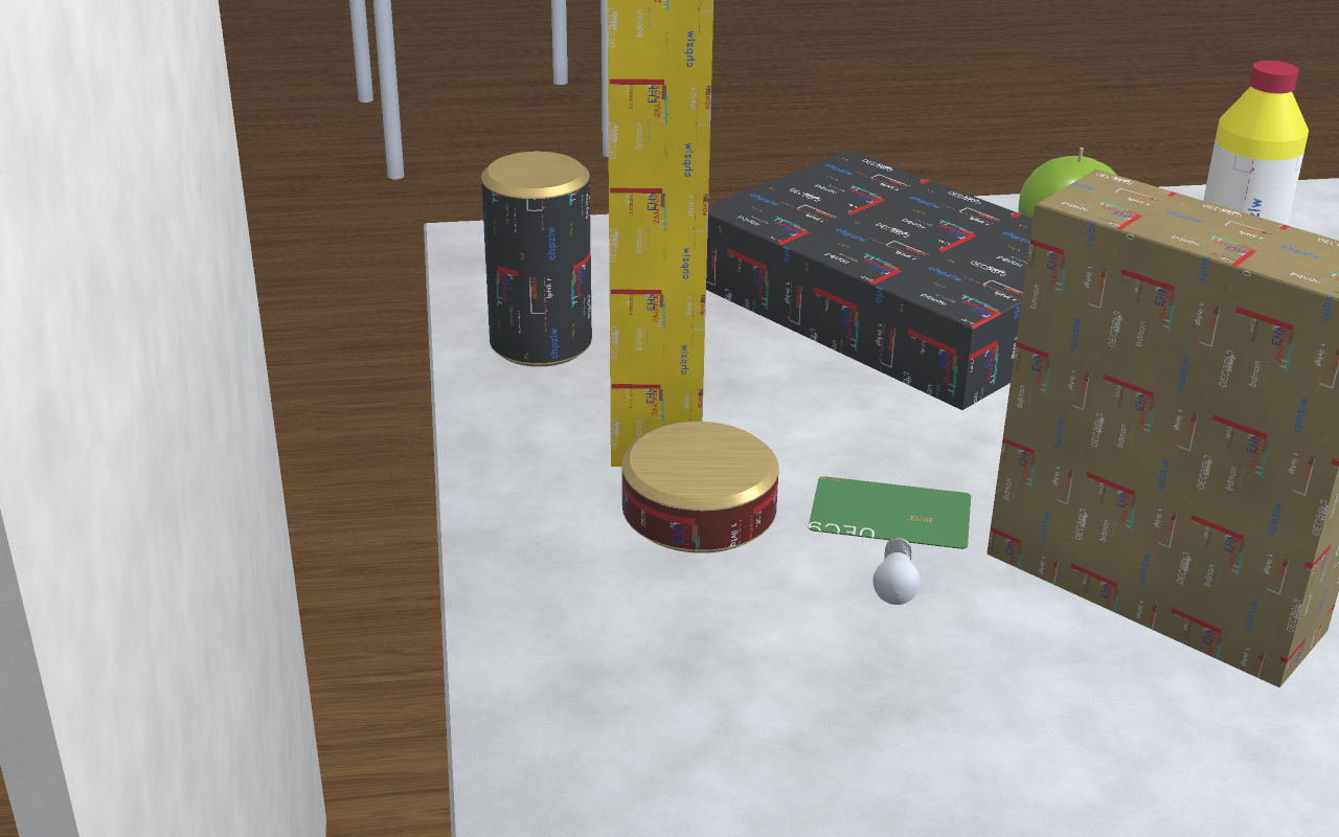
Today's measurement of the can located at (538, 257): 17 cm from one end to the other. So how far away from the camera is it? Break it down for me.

True size ≈ 17.0 cm (your figure)
Opposite edges: (535, 152), (538, 366)
Apparent size = sqrt((538 - 535)^2 + (366 - 152)^2) = 214 px
Focal length ≈ 1650 px
Distance = focal length * true size / apparent size = 1650 * 17.0 / 214 = 131.1 cm
